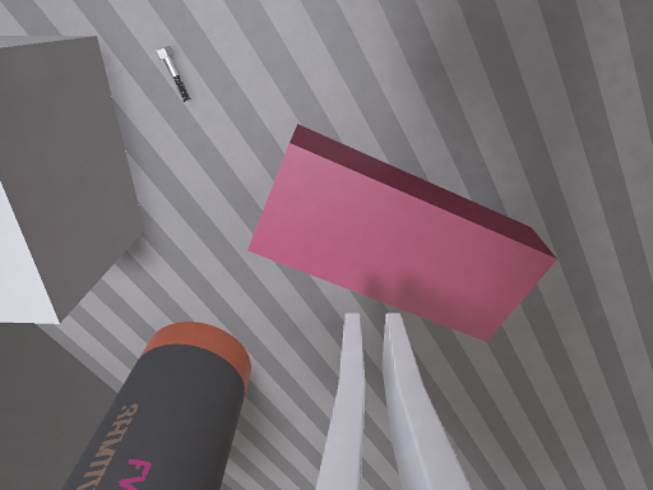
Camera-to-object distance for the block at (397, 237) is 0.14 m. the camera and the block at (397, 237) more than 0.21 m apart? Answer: Nope.
